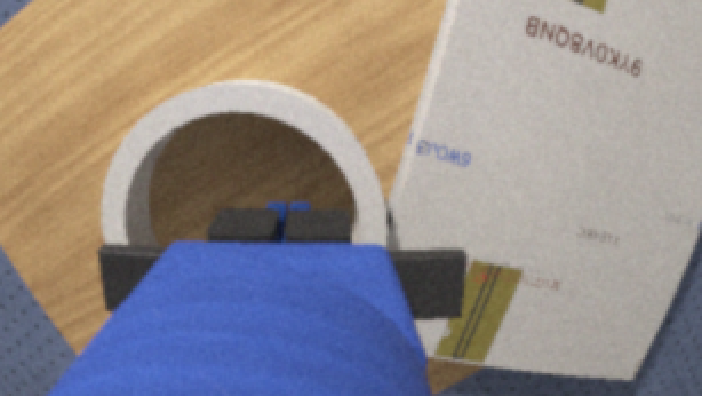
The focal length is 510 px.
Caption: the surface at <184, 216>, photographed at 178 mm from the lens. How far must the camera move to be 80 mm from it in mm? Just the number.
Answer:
98
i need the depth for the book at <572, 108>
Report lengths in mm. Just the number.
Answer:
159
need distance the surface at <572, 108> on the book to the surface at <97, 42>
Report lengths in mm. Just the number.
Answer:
169
